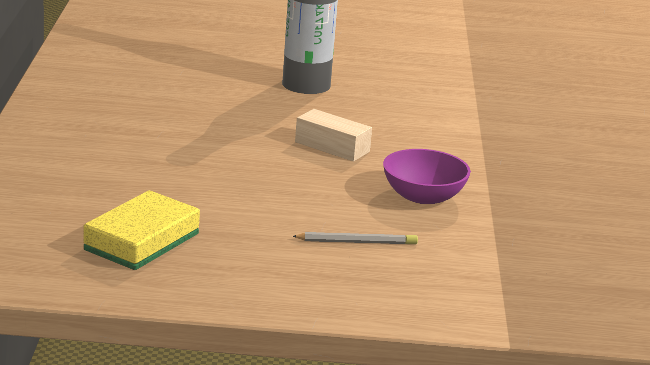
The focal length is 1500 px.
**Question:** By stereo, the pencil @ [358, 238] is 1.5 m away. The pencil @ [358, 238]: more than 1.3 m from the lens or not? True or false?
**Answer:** true

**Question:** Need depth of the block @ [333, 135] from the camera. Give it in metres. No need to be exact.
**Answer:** 1.7

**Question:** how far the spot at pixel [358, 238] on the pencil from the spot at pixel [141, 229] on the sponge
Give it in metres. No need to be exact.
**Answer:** 0.2

